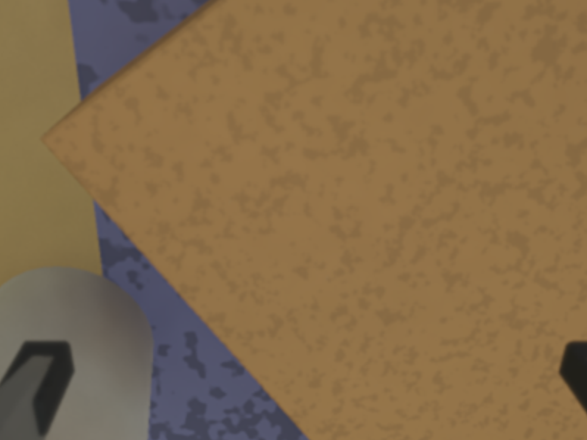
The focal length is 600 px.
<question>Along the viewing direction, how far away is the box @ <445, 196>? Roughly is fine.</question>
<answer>12 cm</answer>
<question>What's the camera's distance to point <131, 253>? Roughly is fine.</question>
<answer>18 cm</answer>
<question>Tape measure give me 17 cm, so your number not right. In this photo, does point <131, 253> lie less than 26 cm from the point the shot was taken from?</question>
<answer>yes</answer>
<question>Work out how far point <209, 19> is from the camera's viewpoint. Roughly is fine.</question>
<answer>10 cm</answer>
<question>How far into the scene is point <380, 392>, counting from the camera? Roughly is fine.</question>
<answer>14 cm</answer>
